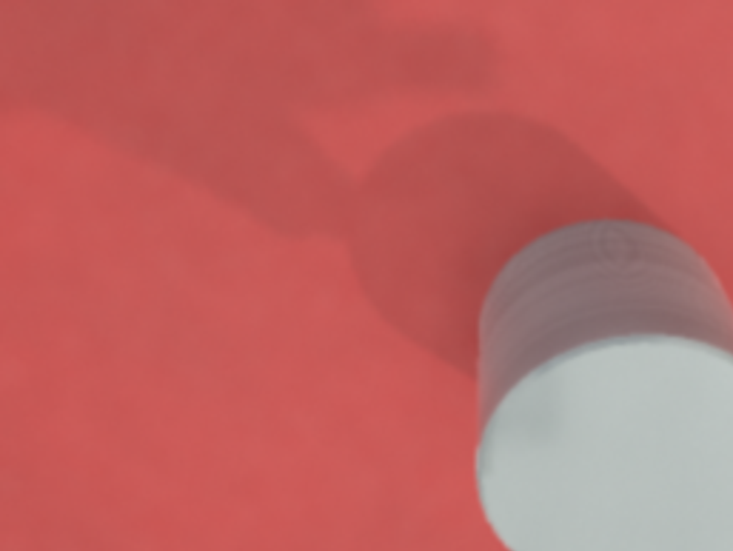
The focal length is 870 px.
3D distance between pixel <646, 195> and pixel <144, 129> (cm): 10
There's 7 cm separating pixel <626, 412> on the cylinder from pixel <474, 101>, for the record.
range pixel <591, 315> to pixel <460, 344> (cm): 6
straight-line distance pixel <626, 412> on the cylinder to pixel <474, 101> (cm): 7
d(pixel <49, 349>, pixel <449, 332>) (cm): 9
